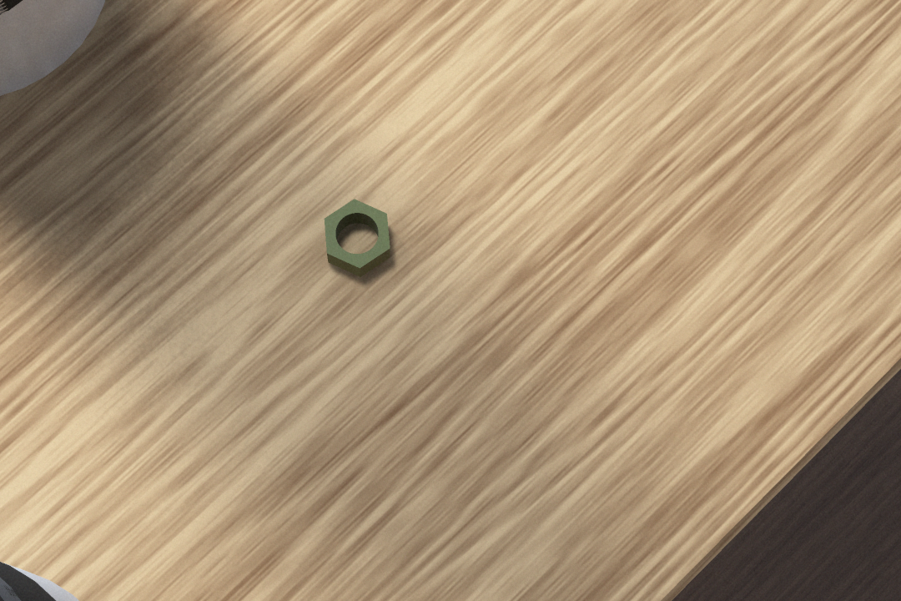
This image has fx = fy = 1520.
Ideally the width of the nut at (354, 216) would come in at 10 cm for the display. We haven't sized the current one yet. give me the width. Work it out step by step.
Depth: about 38.4 cm
Edge pixels: (326, 240), (388, 235)
Span in the image = sqrt((388 - 326)^2 + (240 - 235)^2) = 62 px
Physical span = depth * span in the image / focal length = 38.4 * 62 / 1520 = 1.6 cm
